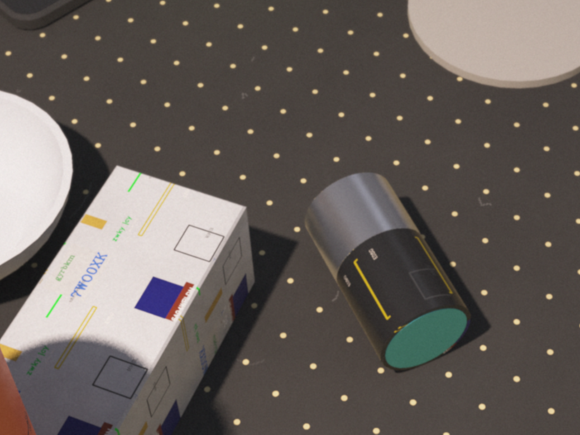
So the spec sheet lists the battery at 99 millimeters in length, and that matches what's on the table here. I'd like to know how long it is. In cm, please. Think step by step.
Actual span = 9.9 cm (from the question)
No estimate is needed, so the answer is 9.9 cm.
